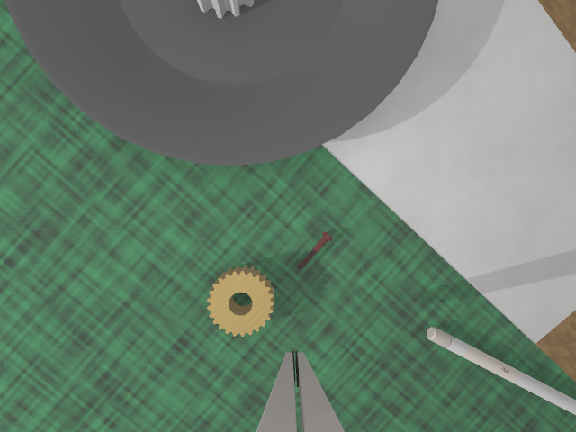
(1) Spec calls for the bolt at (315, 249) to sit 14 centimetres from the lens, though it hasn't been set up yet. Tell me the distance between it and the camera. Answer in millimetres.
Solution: Relative to the camera, the bolt at (315, 249) sits at a depth of 180 millimeters.
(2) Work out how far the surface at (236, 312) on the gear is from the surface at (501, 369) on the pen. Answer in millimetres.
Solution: Taking depth into account, the surface at (236, 312) on the gear and the surface at (501, 369) on the pen are 171 millimeters apart.
